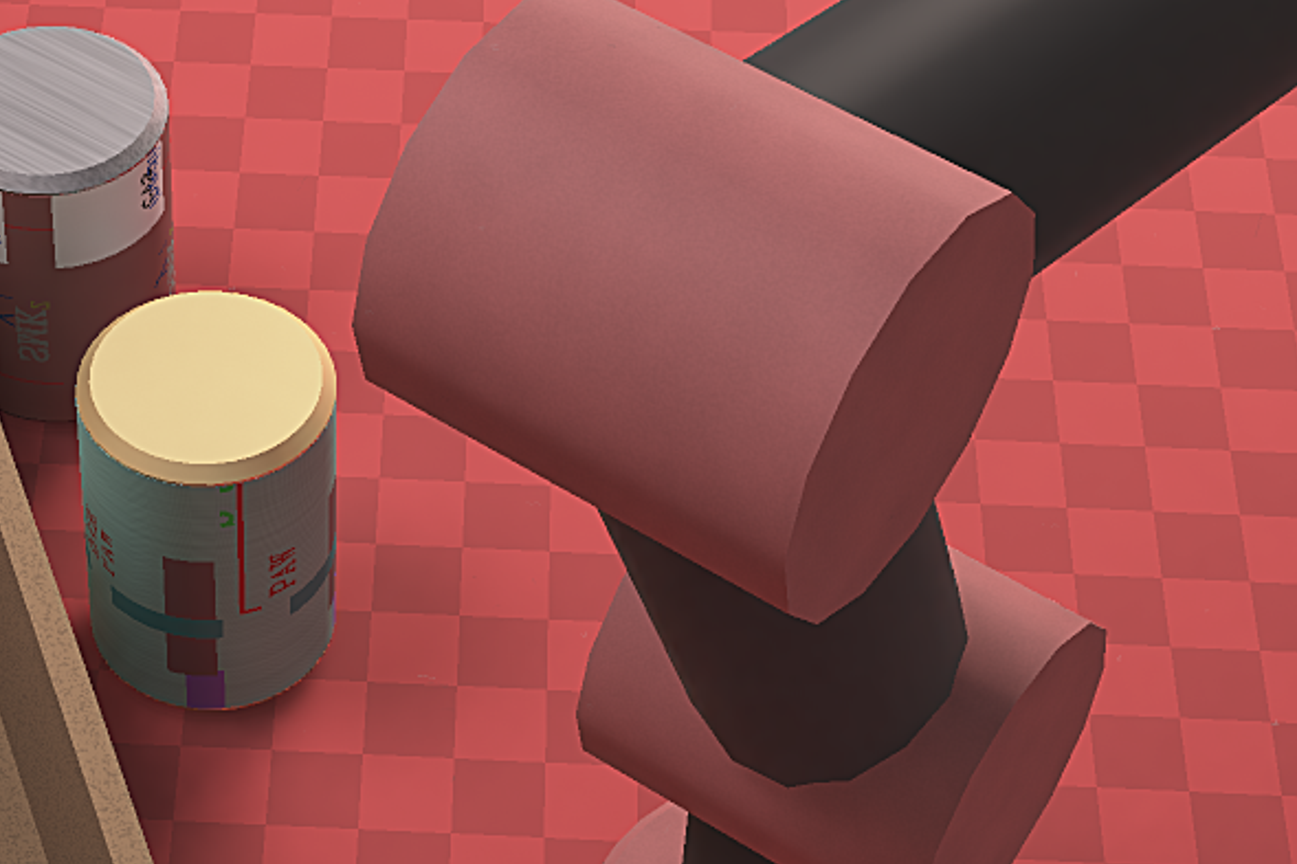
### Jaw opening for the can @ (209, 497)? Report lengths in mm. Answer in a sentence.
It measures about 72 mm.

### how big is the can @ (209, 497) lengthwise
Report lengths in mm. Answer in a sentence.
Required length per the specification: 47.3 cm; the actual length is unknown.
I make the can @ (209, 497) about 125 mm.

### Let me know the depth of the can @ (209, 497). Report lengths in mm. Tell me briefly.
1058 mm.

